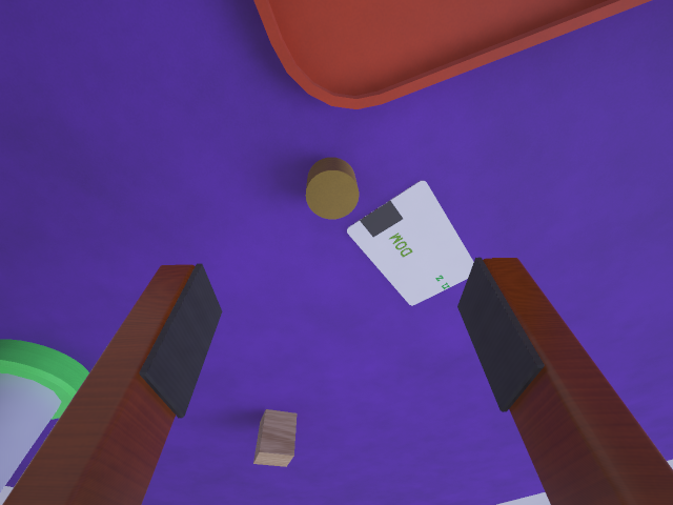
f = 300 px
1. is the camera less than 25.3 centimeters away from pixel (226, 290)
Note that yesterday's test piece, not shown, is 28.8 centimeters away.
Yep.
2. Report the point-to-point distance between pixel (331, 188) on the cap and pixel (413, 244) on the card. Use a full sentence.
As the crow flies, pixel (331, 188) on the cap to pixel (413, 244) on the card is 7.3 centimeters.
